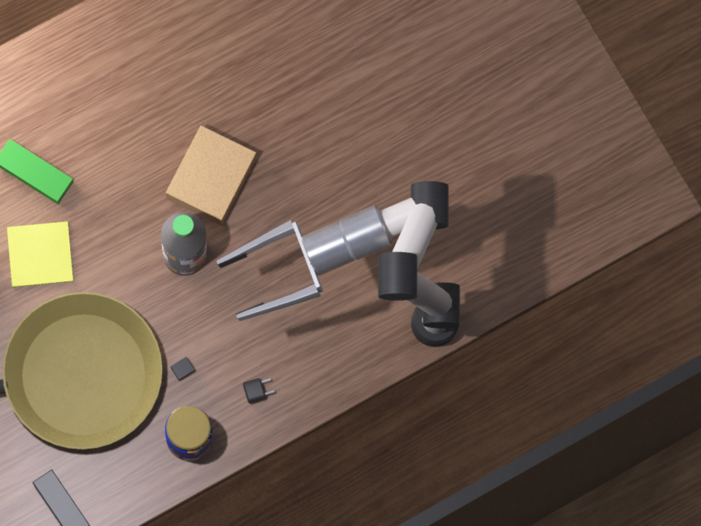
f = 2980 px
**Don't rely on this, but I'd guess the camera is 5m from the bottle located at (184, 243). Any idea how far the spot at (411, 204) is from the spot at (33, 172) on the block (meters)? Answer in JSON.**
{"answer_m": 0.64}

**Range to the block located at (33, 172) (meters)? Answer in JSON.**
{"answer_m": 4.57}

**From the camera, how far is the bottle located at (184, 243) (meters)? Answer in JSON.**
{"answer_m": 4.4}

